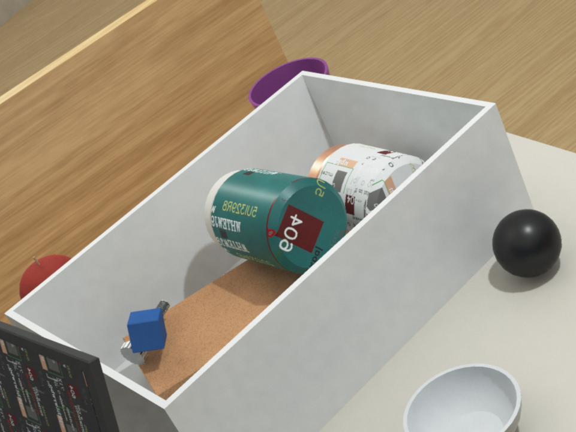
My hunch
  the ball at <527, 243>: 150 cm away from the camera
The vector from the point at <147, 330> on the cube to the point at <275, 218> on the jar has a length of 14 cm.
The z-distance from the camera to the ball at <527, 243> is 94 cm.
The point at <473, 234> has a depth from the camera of 100 cm.
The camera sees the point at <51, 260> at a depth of 120 cm.
